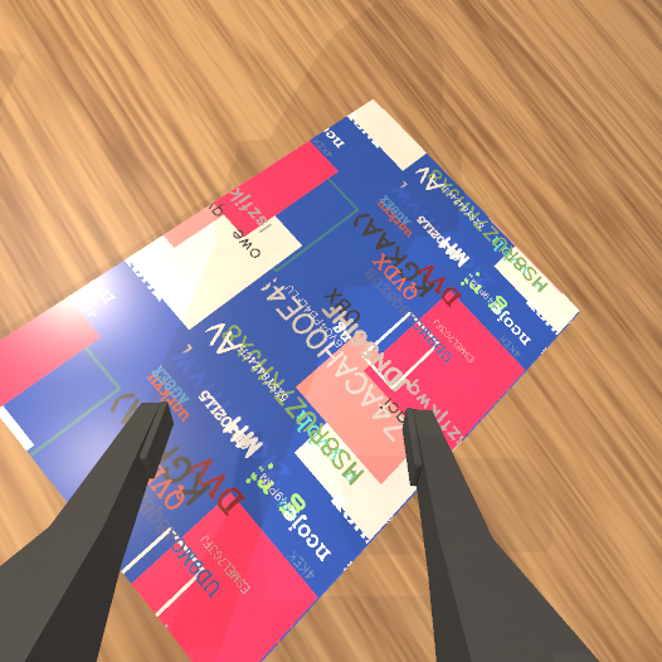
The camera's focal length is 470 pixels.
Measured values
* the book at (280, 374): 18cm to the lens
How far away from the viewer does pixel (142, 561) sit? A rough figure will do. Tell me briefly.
Depth: 15cm.

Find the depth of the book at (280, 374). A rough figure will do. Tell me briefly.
18cm, as you mentioned.

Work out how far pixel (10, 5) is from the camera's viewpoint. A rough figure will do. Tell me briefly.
The camera is 21cm from pixel (10, 5).

